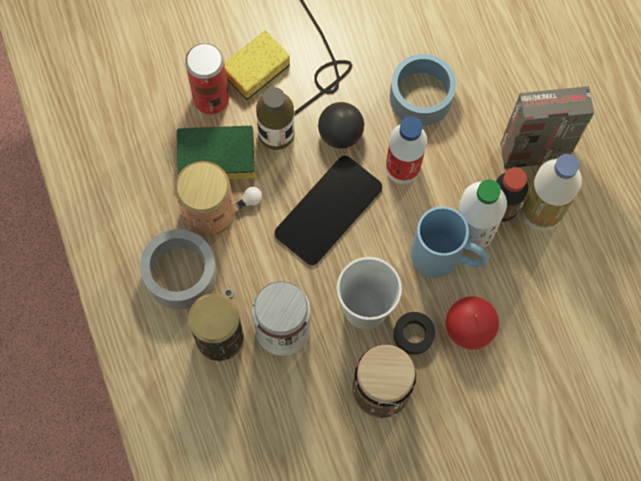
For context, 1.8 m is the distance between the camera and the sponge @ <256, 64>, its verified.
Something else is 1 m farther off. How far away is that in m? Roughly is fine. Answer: 2.8 m
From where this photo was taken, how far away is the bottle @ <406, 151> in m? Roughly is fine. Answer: 1.7 m
